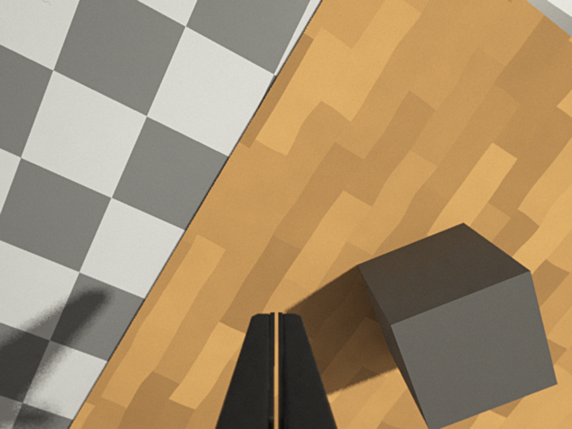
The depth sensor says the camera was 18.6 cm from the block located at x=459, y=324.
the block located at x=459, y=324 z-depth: 18.6 cm
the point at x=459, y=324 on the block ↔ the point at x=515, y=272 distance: 3 cm
